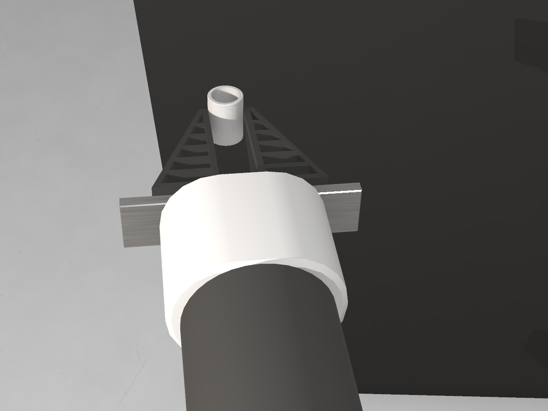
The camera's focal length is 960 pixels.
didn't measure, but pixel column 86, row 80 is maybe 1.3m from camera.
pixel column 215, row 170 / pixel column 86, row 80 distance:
1.2m.
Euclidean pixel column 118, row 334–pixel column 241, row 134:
0.87m.
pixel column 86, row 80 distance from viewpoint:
1.56m.
